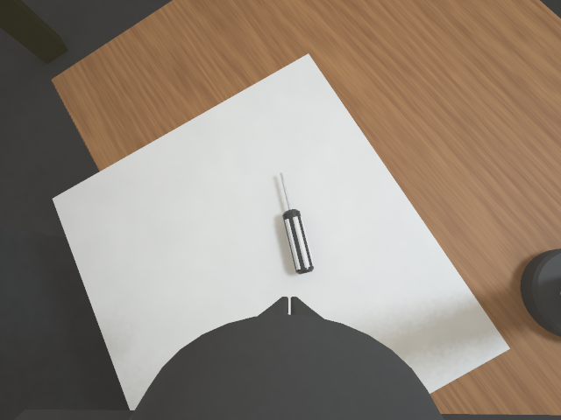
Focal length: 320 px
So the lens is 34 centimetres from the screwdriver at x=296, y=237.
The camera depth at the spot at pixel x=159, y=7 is 125.4 centimetres.
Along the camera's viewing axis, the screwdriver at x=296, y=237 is 34 centimetres out.
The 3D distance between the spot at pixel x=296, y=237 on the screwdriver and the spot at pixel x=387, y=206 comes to 10.8 centimetres.
